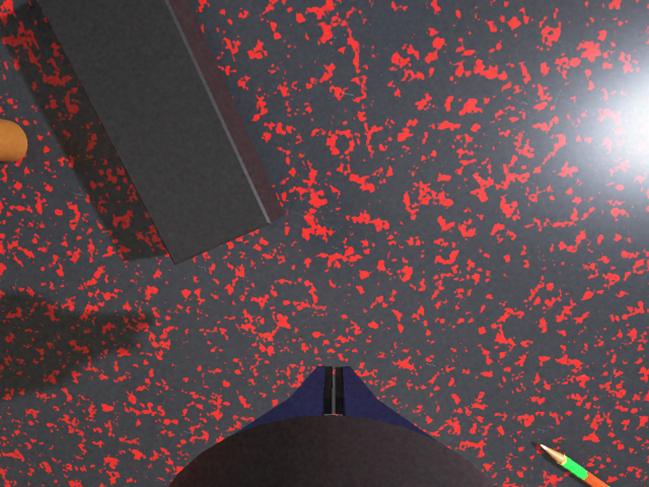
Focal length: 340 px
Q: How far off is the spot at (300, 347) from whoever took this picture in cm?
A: 22 cm
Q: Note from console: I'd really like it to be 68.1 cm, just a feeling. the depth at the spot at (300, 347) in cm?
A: 22 cm
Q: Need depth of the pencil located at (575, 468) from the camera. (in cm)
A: 22.1 cm
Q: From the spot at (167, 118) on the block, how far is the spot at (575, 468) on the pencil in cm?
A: 31.8 cm
